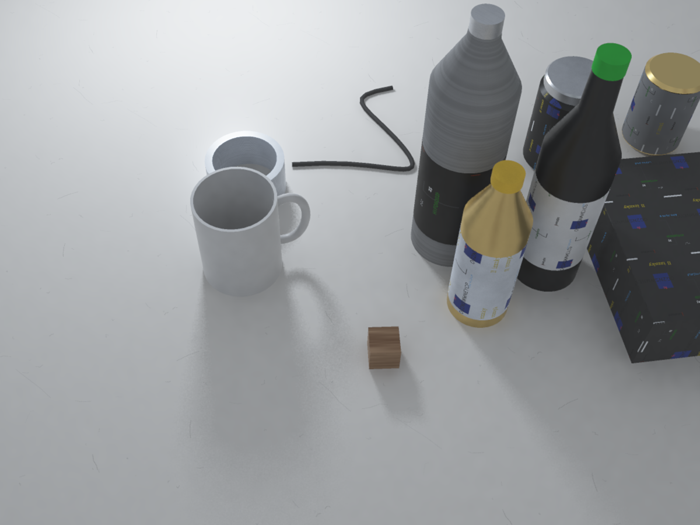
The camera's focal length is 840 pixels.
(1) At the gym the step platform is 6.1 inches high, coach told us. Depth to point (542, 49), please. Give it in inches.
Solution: 47
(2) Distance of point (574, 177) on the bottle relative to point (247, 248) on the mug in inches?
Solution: 13
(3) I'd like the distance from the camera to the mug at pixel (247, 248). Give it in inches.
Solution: 33.9
